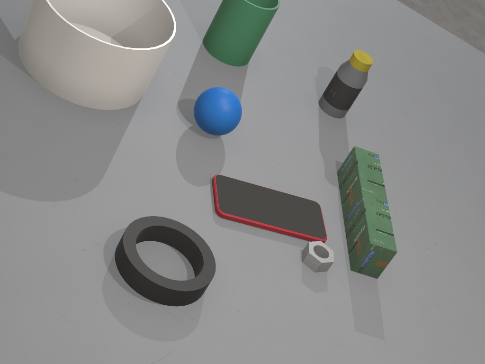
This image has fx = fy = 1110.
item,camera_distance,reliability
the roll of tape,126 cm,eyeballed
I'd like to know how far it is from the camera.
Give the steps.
Physical size ~ 10.1 cm
Endpoints: (121, 238), (208, 284)
Size in the image = sqrt((208 - 121)**2 + (284 - 238)**2) = 98 px
Depth = focal length * physical size / size in the image = 1110 * 10.1 / 98 = 114.4 cm
